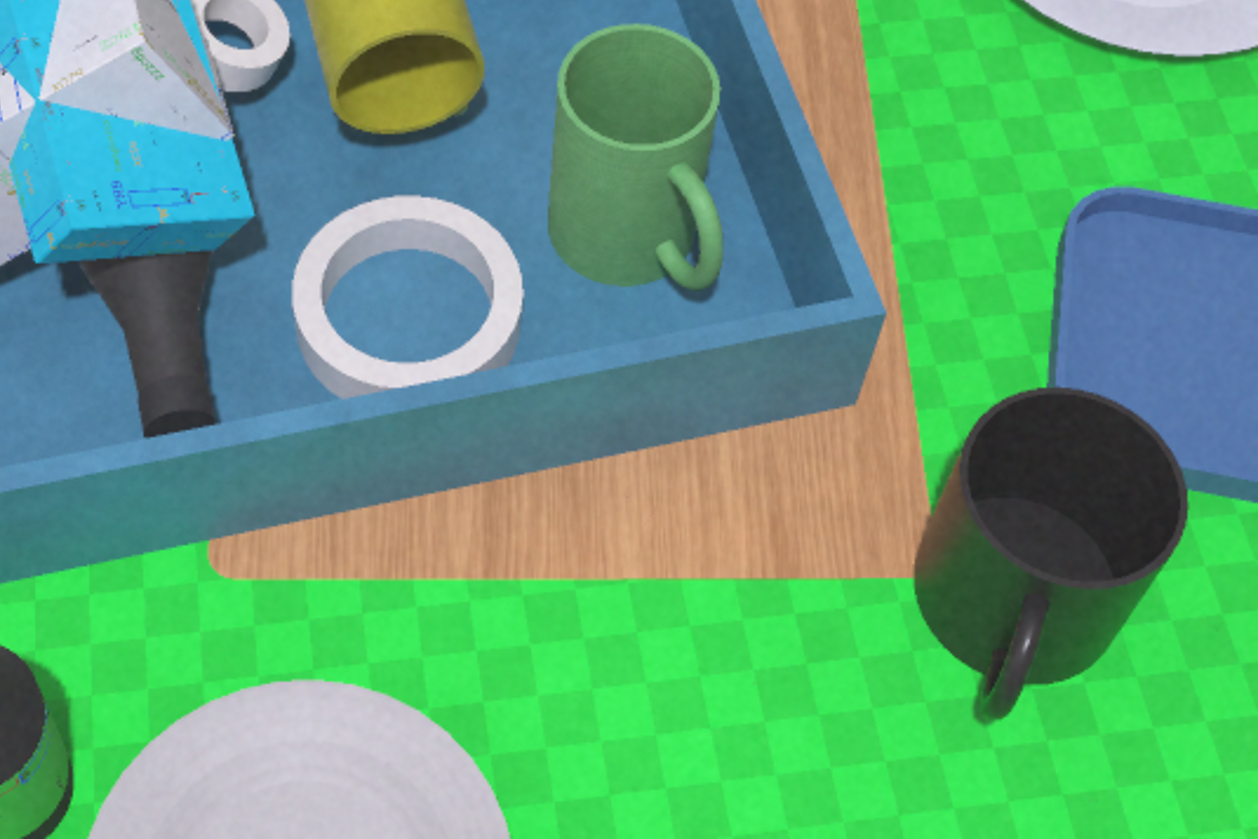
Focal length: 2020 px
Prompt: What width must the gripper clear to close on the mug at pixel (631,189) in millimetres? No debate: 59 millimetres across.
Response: 59 millimetres

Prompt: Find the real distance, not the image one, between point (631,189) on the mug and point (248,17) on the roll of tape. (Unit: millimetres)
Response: 195 millimetres

